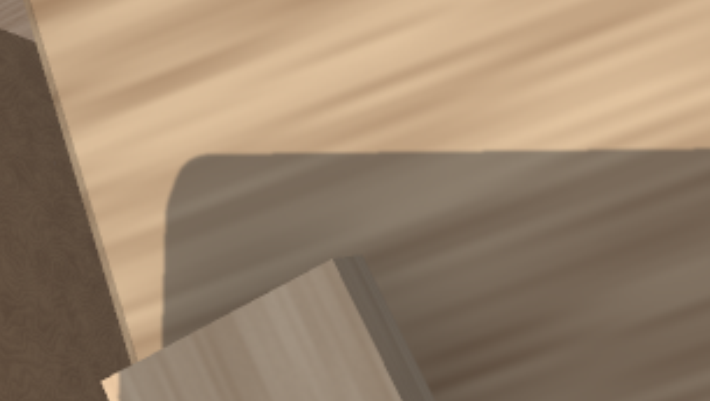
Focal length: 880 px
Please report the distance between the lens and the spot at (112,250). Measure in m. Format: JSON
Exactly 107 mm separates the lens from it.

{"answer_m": 0.107}

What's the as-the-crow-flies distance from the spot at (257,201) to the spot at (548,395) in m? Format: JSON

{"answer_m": 0.039}

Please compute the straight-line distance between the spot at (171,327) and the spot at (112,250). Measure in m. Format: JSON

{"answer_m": 0.012}

